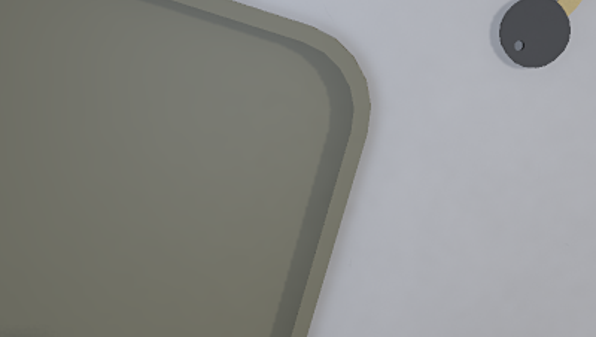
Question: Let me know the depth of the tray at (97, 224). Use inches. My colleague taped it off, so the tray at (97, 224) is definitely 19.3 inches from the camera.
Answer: 19.3 inches.

